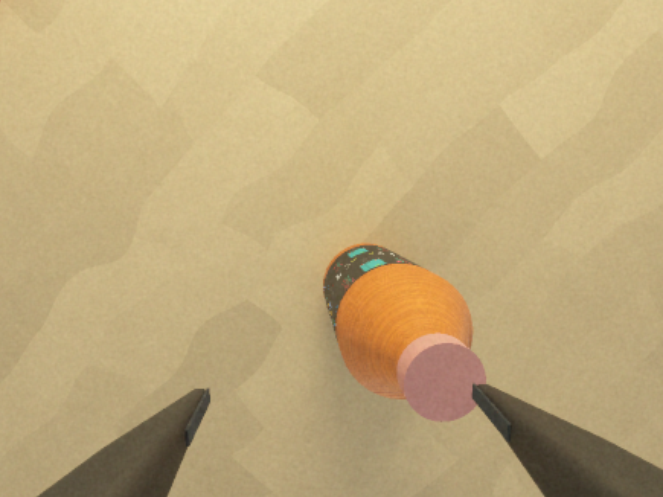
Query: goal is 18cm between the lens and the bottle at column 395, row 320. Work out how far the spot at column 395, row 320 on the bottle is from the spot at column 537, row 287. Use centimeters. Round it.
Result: 23
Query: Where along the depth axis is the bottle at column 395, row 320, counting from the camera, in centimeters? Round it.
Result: 21
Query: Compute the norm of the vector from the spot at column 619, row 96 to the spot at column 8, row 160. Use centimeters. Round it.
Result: 45
